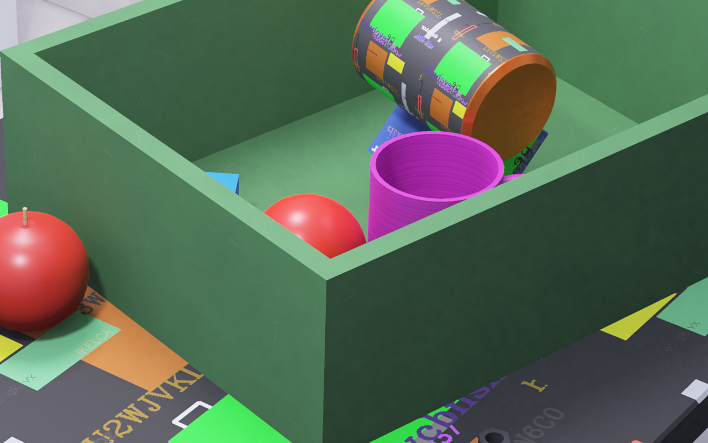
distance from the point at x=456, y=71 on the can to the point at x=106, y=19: 0.7 feet.
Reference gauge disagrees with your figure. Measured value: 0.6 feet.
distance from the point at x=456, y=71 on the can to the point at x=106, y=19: 0.6 feet.
